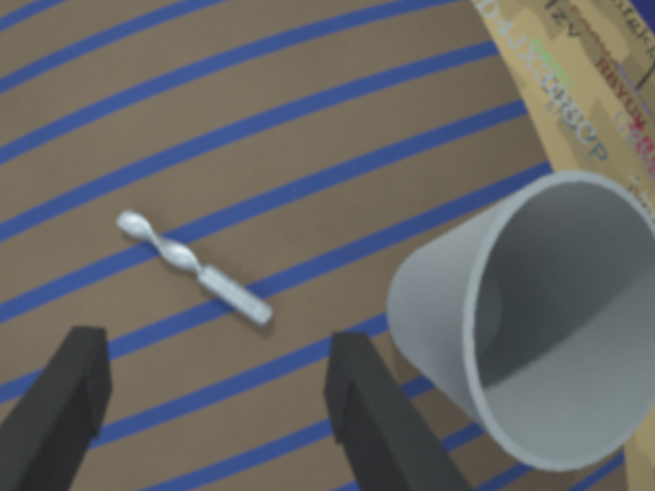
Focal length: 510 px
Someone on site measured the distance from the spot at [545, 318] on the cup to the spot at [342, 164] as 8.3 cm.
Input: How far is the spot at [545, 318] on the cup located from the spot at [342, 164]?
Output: 8.3 cm
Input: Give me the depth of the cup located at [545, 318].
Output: 15.4 cm
